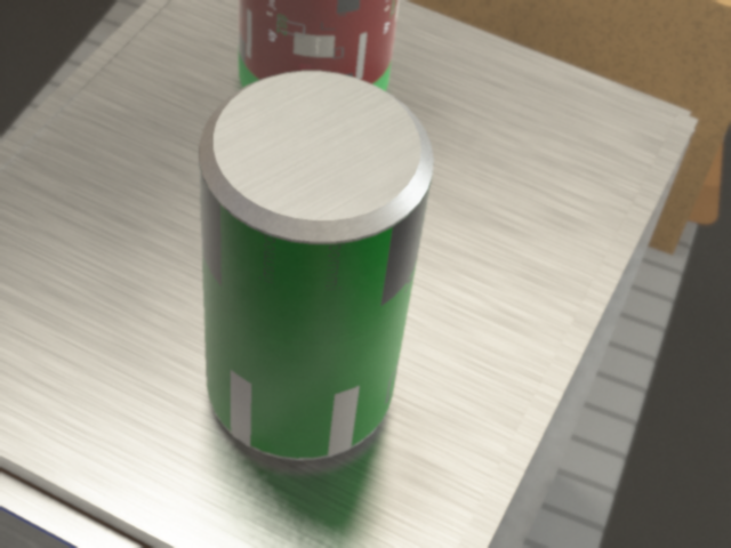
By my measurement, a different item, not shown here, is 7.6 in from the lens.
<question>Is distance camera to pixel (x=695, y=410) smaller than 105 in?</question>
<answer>yes</answer>
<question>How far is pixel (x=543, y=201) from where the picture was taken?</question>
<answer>Pixel (x=543, y=201) sits about 20 in away.</answer>
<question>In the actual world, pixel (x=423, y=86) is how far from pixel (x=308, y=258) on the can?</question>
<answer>Close to 9 in.</answer>
